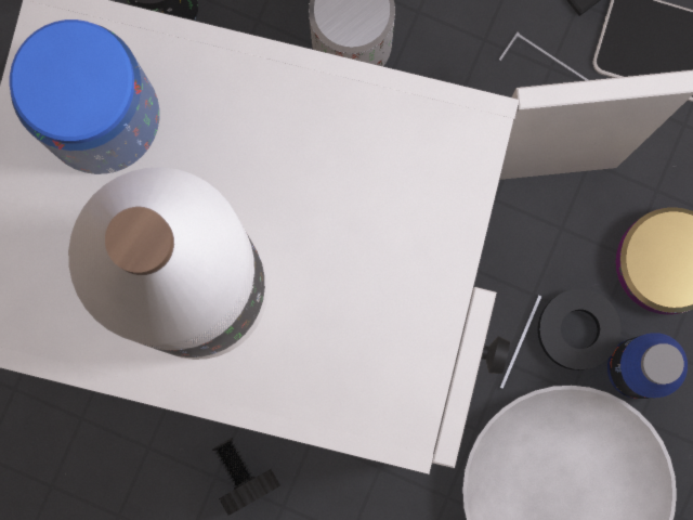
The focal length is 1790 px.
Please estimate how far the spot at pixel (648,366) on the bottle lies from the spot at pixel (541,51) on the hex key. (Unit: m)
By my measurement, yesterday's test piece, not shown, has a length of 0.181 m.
0.297
